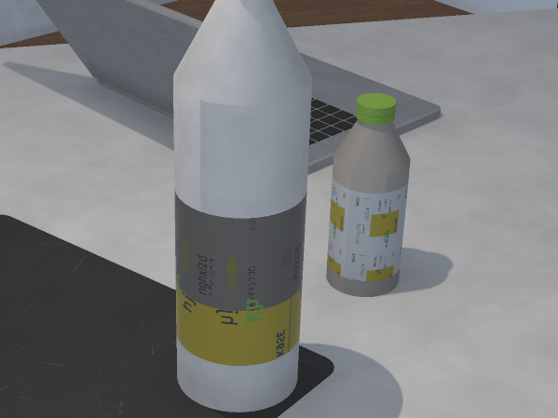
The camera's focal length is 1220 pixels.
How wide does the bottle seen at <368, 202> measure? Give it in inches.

2

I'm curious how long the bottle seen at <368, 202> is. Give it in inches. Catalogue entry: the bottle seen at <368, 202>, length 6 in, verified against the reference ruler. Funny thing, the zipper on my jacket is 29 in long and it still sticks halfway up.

6

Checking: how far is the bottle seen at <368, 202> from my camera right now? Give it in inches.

34

